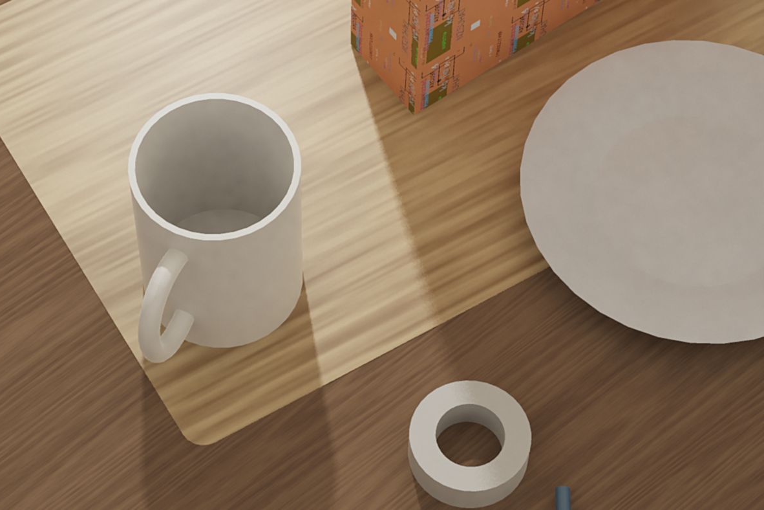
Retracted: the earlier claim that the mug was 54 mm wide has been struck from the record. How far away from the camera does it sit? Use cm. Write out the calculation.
True size ≈ 7.5 cm
Edge pixels: (137, 230), (301, 220)
Size in the image = √((301 − 137)² + (230 − 220)²) = 164 px
Focal length ≈ 2380 px
Depth = focal length × true size ÷ size in the image = 2380 × 7.5 ÷ 164 = 108.8 cm
